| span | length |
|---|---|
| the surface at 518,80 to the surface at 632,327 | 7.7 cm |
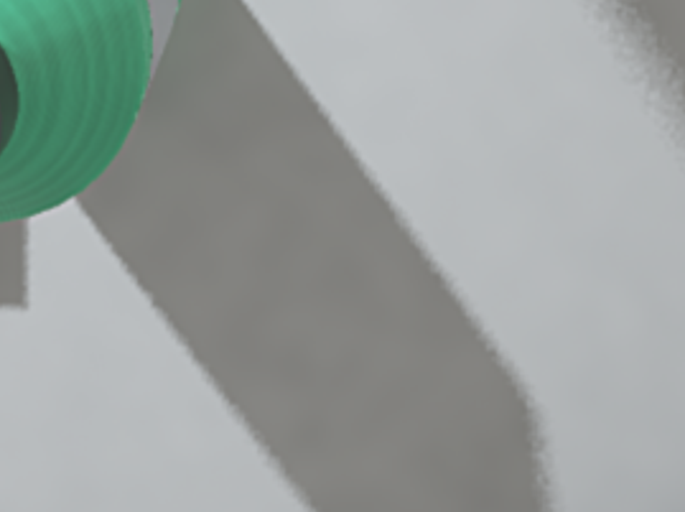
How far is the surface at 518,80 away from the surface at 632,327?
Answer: 7.7 cm
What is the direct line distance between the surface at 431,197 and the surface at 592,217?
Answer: about 4.2 cm
